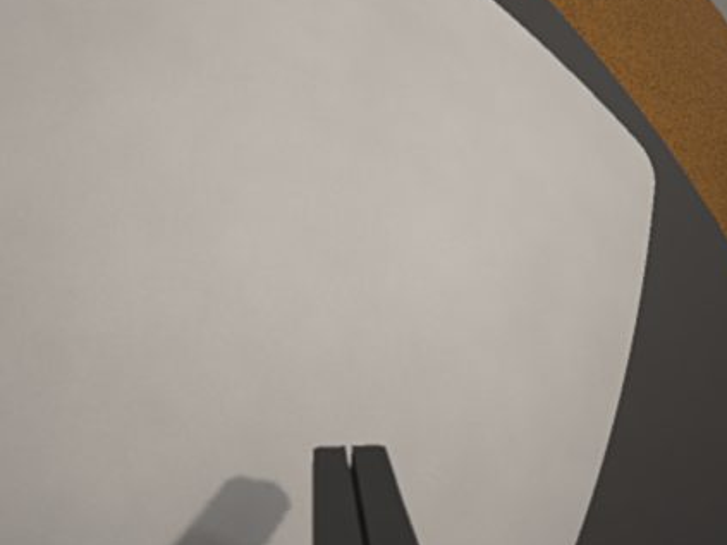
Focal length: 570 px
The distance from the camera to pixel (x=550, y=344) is 13.3 centimeters.
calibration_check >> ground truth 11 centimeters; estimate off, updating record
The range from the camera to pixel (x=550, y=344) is 11 centimeters.
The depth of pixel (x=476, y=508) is 9.2 centimeters.
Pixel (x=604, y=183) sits 13.6 centimeters from the camera.
